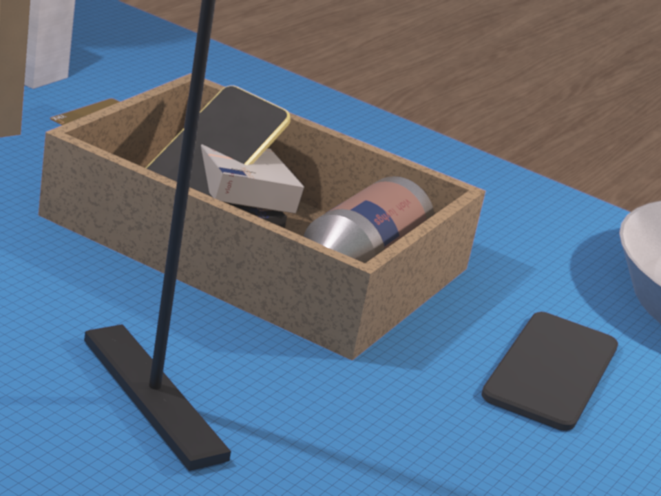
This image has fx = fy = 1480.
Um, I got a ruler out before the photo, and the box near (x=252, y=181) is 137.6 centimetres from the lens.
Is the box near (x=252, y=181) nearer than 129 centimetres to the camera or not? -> No.
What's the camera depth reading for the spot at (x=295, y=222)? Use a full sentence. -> Seen from the camera, the spot at (x=295, y=222) lies at a depth of 147.4 centimetres.
